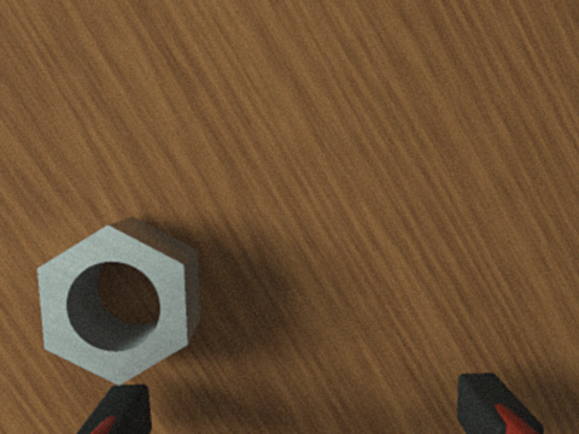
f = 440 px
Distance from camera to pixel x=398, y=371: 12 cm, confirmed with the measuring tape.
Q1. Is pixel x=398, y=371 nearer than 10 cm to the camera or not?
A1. No

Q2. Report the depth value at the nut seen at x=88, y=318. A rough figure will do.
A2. Around 11 cm

